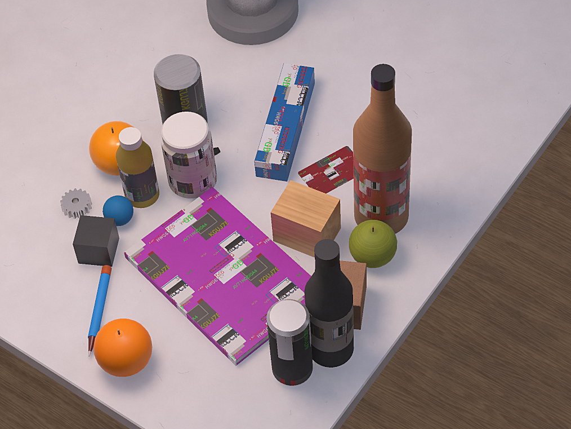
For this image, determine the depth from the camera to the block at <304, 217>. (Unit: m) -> About 1.98 m.
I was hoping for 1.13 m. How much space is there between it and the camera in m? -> About 1.98 m.
